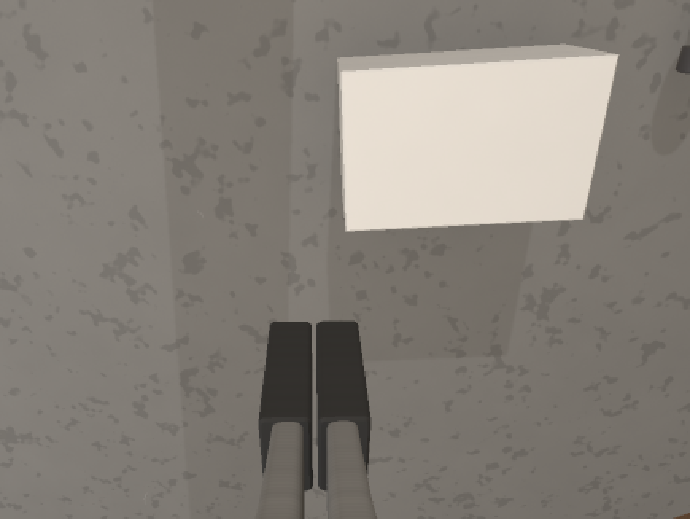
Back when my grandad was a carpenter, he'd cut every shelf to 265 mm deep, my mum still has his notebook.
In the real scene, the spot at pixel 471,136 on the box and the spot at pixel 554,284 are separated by 122 mm, point to point.
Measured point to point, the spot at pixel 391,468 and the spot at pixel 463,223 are 202 mm apart.
